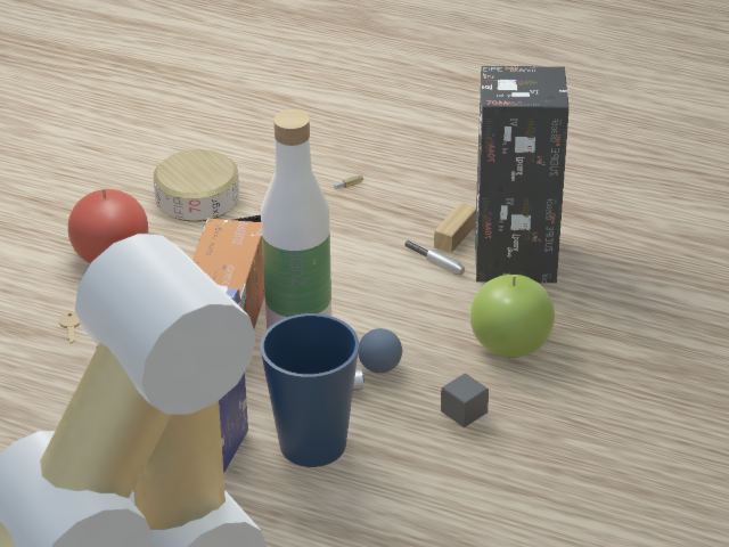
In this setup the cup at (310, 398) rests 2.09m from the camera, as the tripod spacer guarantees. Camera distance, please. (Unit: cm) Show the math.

Depth ≈ 209.0 cm (given)
So the depth is 209.0 cm.
